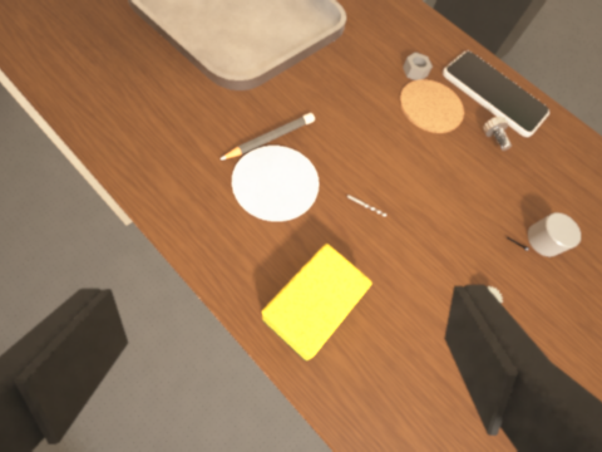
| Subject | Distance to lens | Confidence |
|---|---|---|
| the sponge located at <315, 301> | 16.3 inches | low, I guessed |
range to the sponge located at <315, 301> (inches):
11.5
